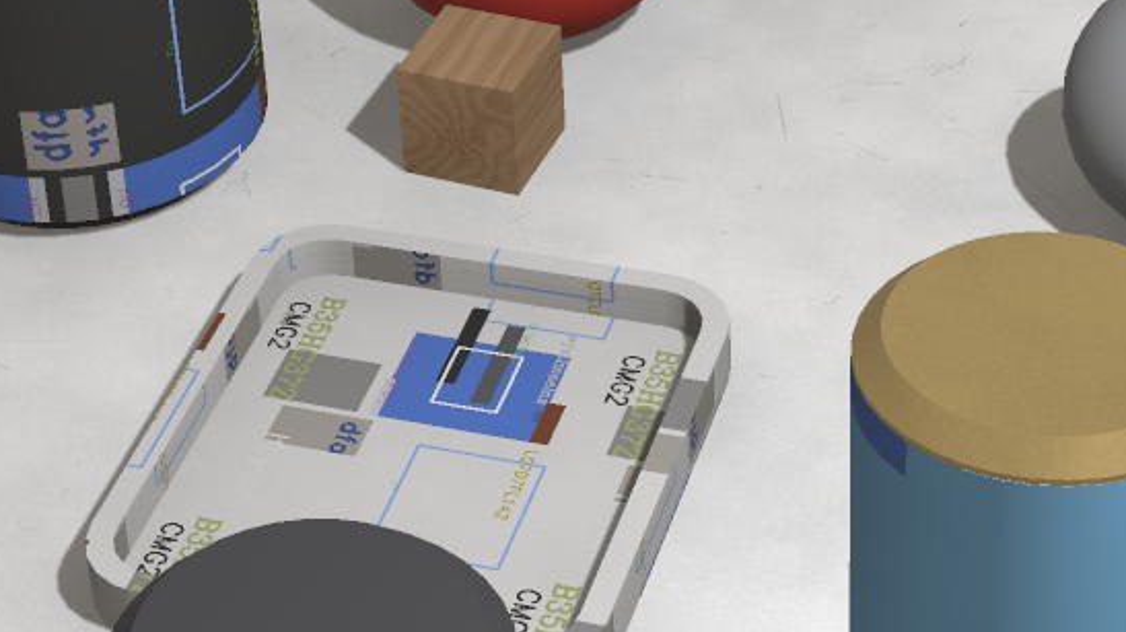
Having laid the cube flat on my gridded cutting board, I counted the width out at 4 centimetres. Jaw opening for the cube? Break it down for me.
Real size = 4.0 cm, as given
Answer: 4.0 cm
